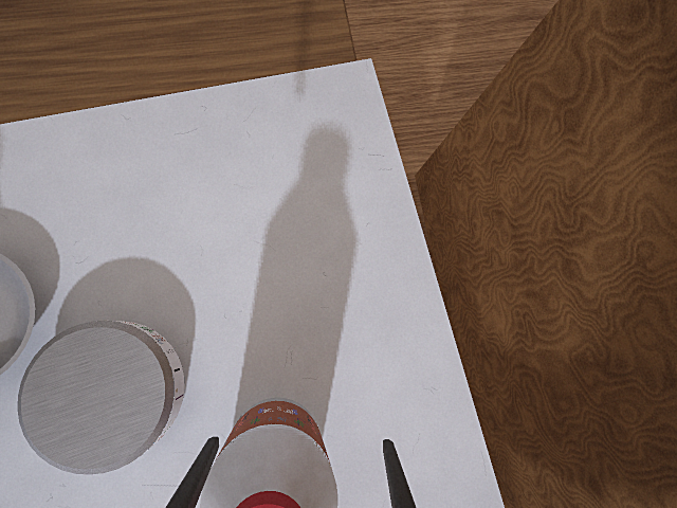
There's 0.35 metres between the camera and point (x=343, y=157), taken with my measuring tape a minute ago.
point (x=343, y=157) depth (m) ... 0.35
